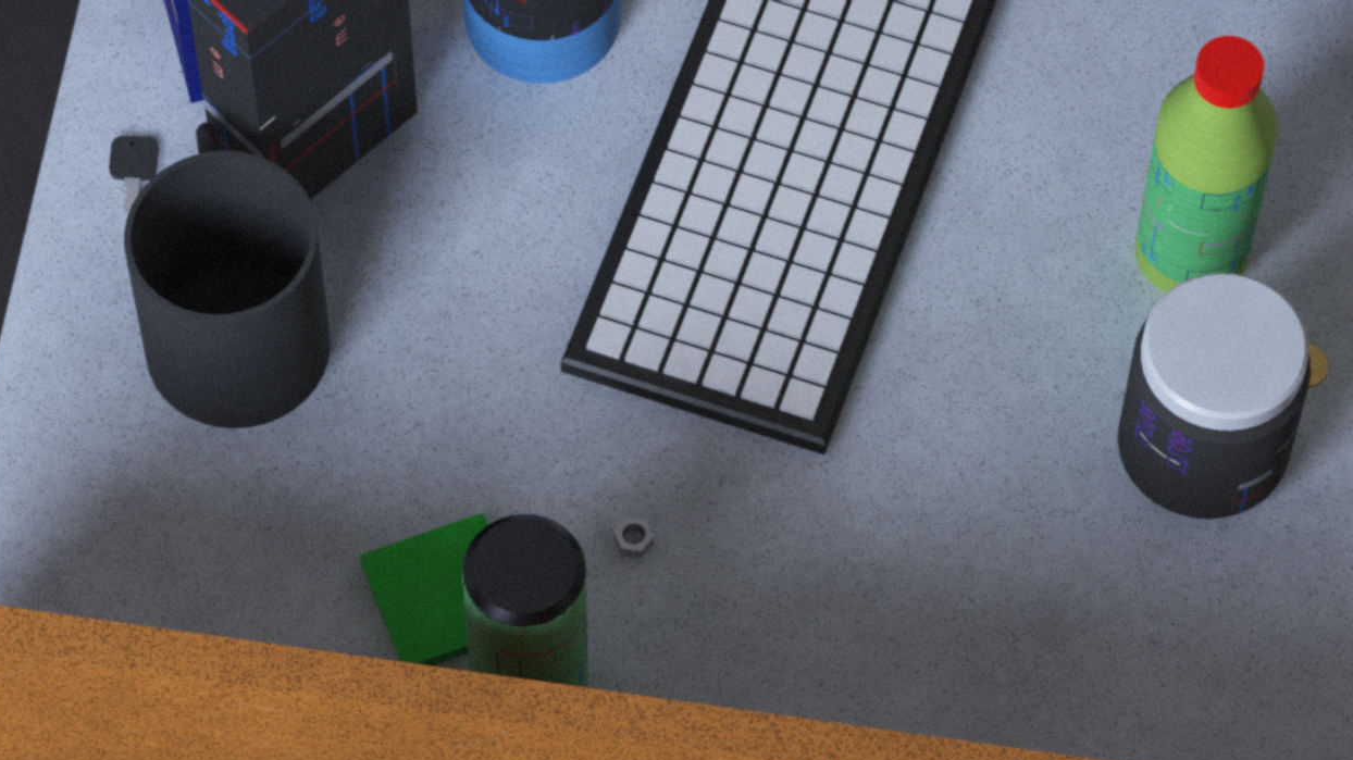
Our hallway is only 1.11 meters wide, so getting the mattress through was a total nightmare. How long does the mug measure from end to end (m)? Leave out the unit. 0.14
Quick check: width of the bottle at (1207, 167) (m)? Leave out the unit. 0.05
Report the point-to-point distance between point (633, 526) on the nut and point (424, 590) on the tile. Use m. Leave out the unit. 0.1
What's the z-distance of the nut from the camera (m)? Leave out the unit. 2.27
